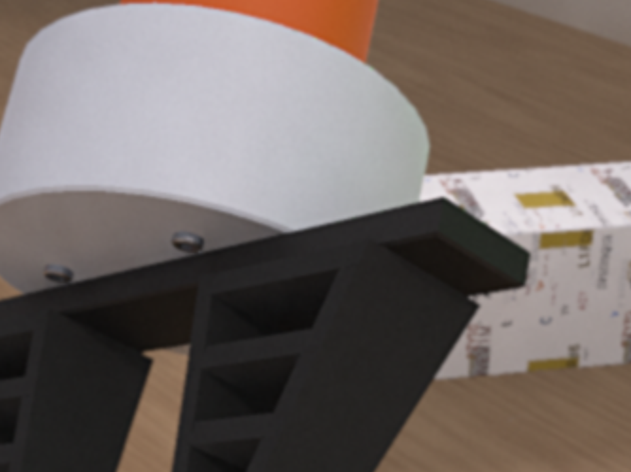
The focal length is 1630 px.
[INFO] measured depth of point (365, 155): 0.254 m
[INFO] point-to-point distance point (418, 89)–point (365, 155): 0.827 m
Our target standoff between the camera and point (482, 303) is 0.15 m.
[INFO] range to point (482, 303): 0.73 m
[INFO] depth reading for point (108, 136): 0.244 m
